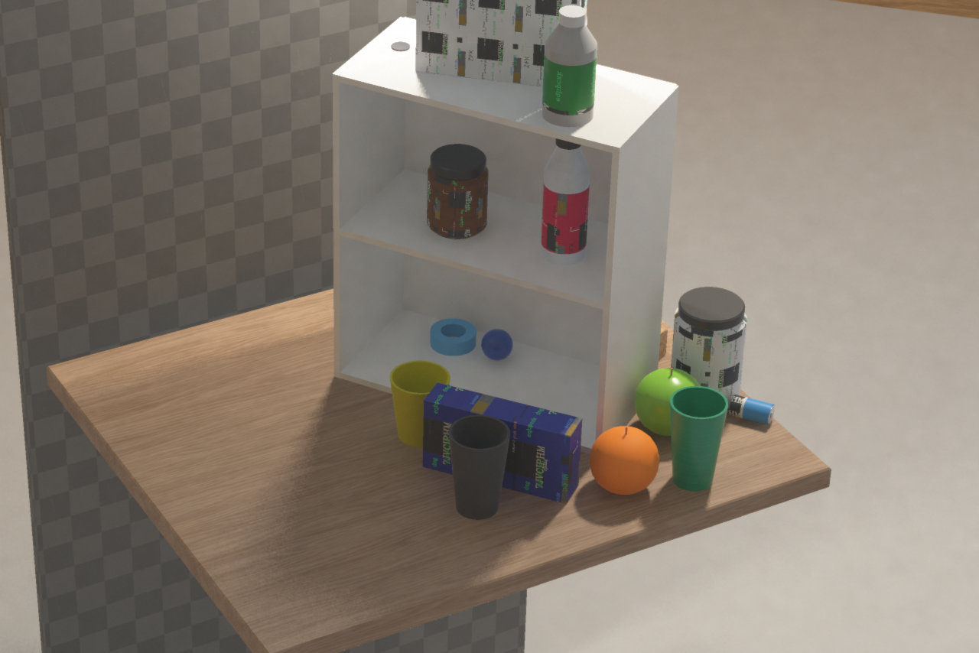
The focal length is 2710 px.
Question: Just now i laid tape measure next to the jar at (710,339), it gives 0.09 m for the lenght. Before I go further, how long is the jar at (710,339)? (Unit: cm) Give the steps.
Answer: Actual size ≈ 9.0 cm, as given
So the length is 9.0 cm.
